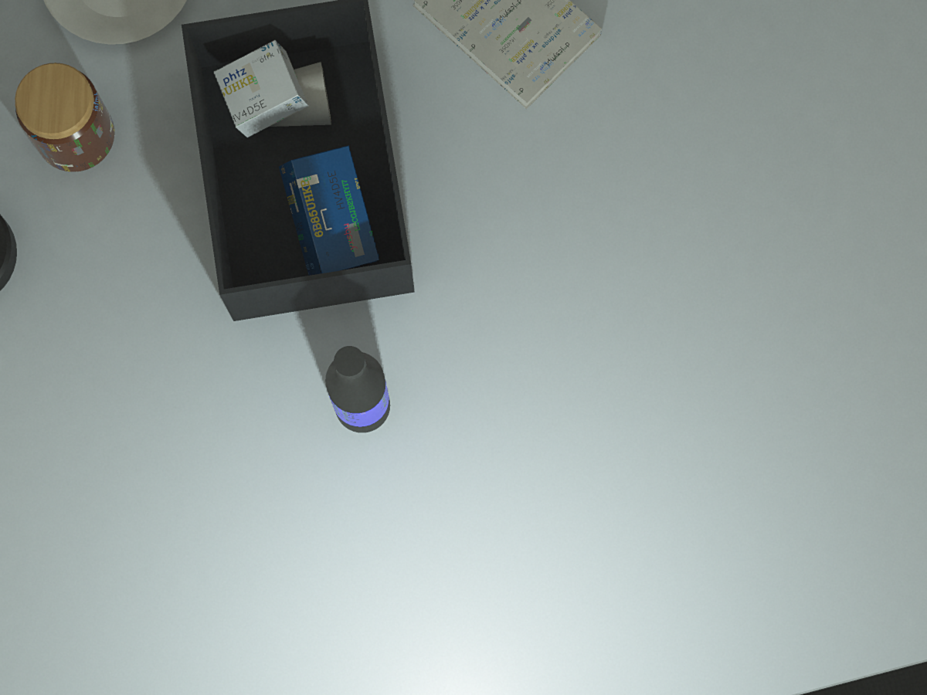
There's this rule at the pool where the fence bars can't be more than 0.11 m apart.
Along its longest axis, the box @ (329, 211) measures 0.12 m.
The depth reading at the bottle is 1.92 m.
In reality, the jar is 0.09 m wide.
